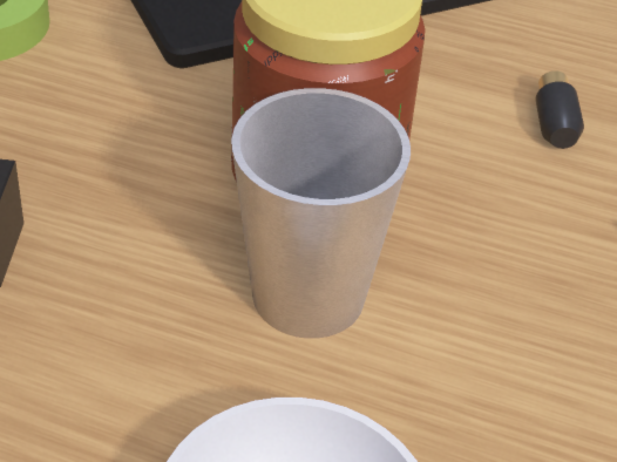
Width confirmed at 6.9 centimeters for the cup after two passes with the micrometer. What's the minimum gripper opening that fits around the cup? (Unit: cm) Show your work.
Physical size = 6.9 cm (given)
There's nothing to calculate: the width is 6.9 cm.
